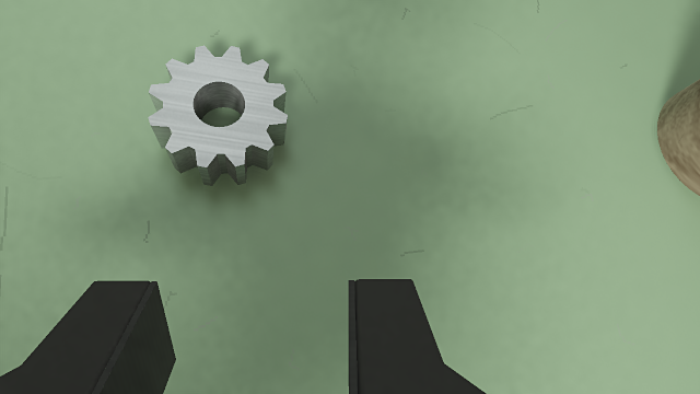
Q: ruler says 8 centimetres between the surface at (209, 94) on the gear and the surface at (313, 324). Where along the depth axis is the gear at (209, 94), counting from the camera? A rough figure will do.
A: about 16 centimetres
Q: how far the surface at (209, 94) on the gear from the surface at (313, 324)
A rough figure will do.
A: 8 centimetres
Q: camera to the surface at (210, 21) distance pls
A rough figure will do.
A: about 18 centimetres
